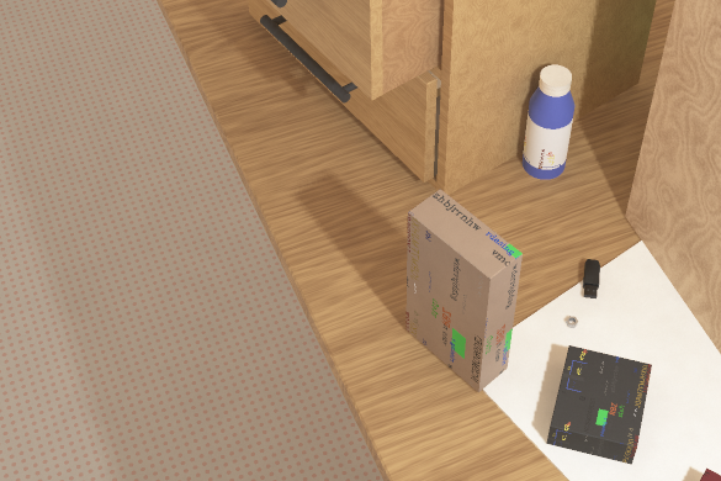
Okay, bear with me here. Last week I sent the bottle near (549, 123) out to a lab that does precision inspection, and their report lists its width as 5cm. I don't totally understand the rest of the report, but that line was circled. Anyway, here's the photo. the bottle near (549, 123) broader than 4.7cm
yes
